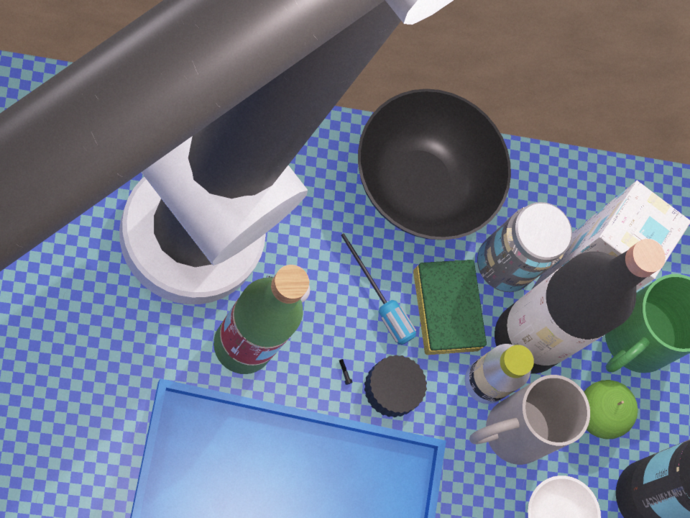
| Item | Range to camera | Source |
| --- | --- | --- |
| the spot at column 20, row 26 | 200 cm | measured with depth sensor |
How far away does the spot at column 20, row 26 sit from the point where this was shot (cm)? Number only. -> 200
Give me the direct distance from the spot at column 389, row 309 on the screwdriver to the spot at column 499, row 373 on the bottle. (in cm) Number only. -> 13
